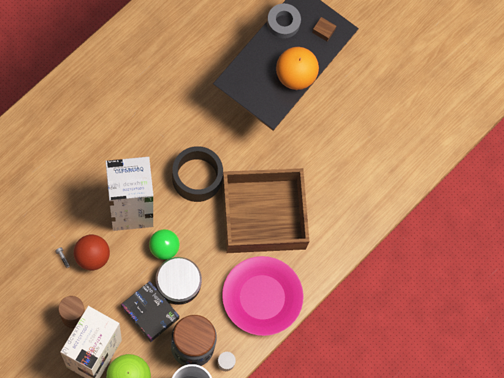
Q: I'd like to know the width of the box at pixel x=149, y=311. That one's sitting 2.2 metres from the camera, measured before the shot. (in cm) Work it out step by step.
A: Depth ≈ 220.0 cm (your figure)
Edge pixels: (135, 293), (165, 329)
Span in the image = √((165 − 135)² + (329 − 293)²) = 47 px
Focal length ≈ 1200 px
Physical span = depth × span in the image / focal length = 220.0 × 47 / 1200 = 8.6 cm
